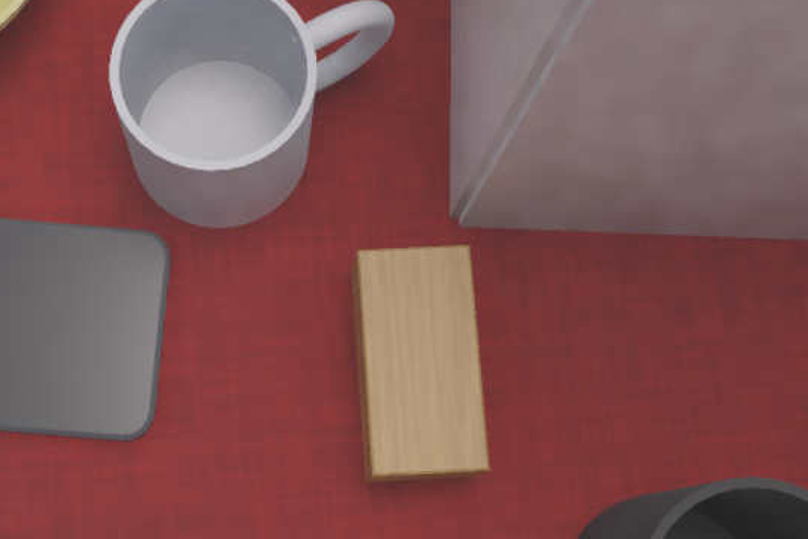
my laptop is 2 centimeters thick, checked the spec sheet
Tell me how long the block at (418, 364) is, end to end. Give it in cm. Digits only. 7.8
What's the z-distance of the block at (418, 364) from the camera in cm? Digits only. 52.8
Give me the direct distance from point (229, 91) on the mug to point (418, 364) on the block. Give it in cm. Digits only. 13.1
